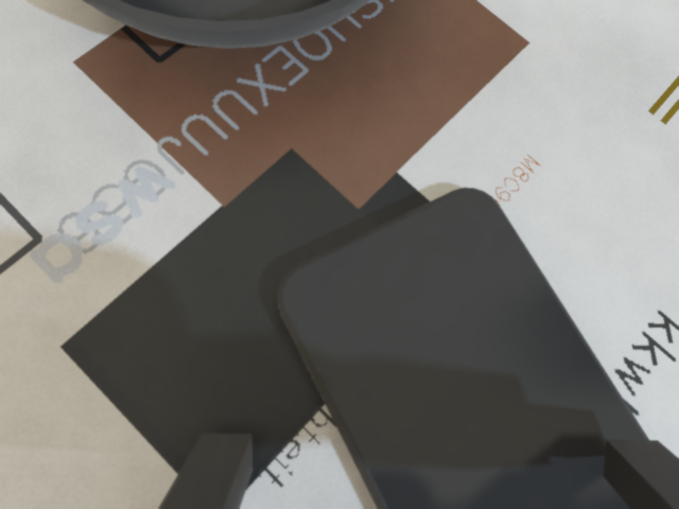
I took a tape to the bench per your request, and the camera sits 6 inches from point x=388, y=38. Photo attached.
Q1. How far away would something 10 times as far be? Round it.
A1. 60 inches

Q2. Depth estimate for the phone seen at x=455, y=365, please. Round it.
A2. 5 inches

